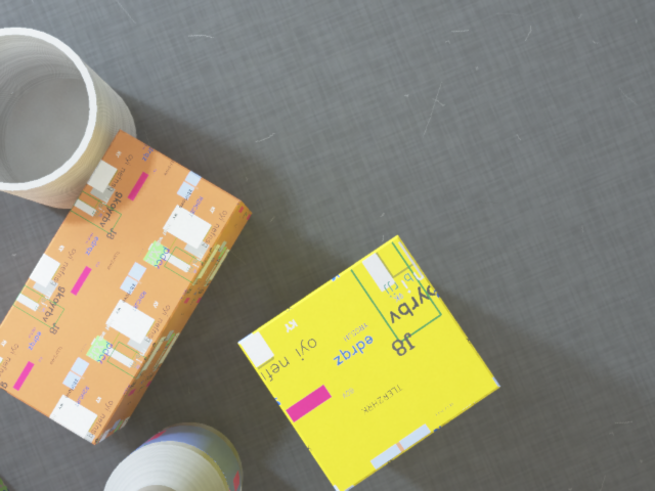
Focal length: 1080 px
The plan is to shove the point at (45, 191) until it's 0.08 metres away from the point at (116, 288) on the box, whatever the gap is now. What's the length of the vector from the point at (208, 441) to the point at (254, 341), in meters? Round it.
~0.15 metres
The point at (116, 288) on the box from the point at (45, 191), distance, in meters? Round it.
~0.05 metres
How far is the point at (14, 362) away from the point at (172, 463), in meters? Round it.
~0.09 metres
